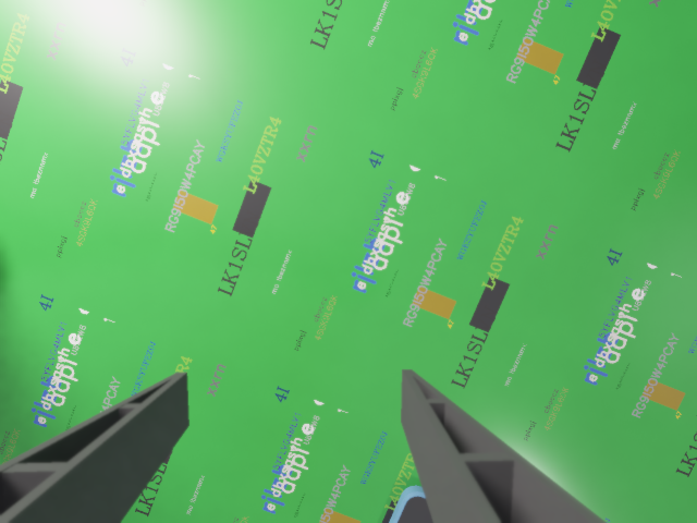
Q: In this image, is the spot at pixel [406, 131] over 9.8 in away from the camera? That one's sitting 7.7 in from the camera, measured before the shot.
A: no
